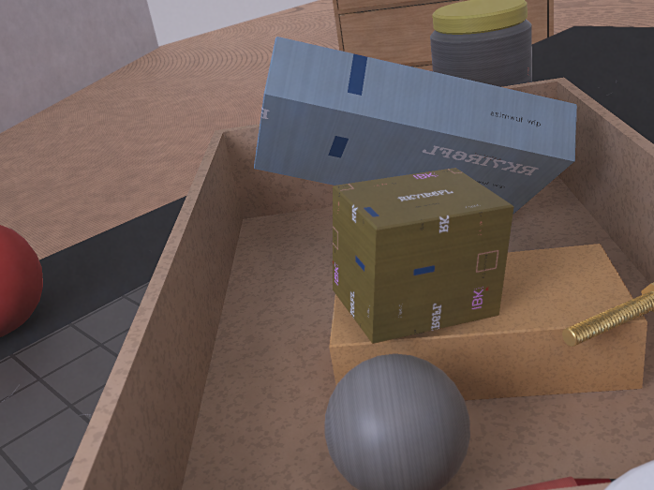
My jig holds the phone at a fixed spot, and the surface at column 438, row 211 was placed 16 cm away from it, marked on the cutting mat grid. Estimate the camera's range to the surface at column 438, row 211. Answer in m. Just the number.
0.16
